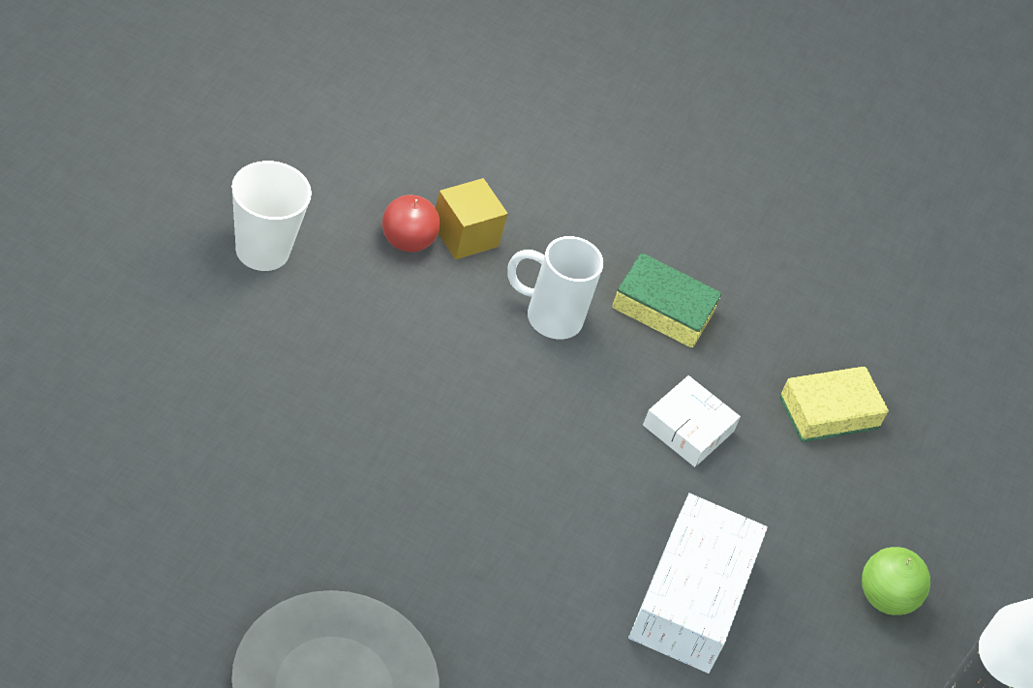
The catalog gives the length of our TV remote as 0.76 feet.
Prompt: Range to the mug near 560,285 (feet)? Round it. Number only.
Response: 8

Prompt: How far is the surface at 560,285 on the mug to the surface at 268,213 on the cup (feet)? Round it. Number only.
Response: 1

